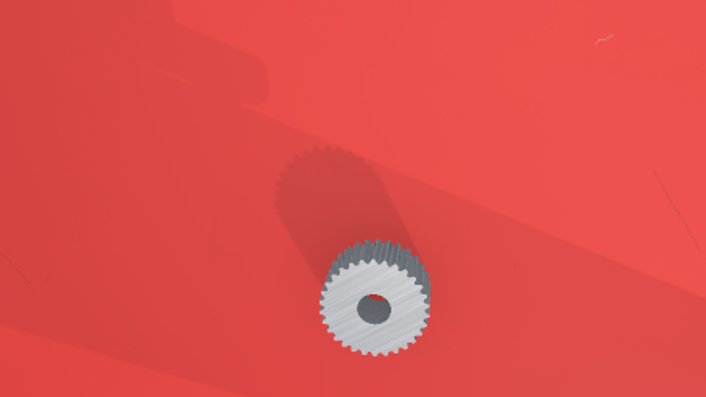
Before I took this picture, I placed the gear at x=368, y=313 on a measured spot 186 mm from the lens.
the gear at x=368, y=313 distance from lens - 186 mm
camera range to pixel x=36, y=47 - 180 mm
